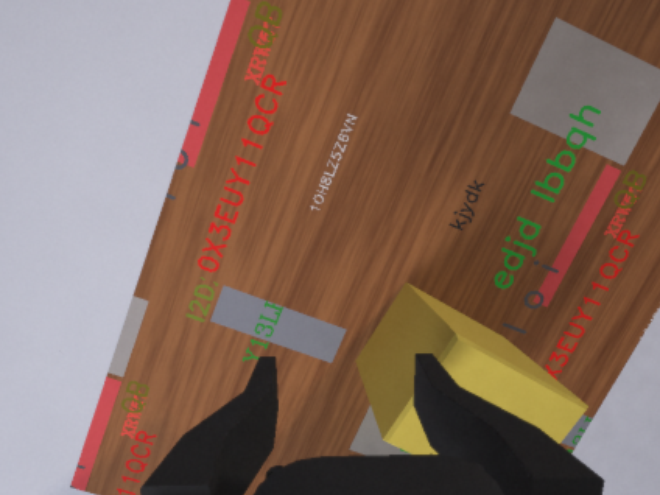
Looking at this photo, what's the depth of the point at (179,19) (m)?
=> about 0.174 m
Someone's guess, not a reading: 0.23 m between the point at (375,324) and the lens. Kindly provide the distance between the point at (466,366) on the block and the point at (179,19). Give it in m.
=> about 0.182 m
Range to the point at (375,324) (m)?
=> about 0.212 m
